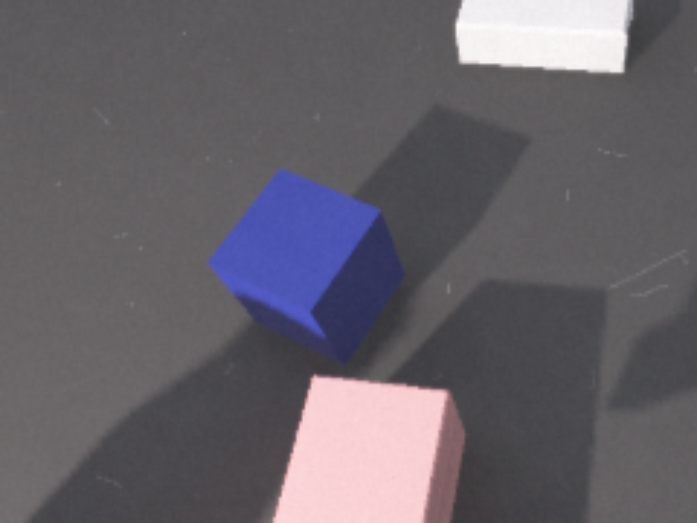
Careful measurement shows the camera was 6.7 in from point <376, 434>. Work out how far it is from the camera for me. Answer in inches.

Depth: 6.7 in.

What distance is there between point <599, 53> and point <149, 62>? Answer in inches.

It comes to 6.9 in.

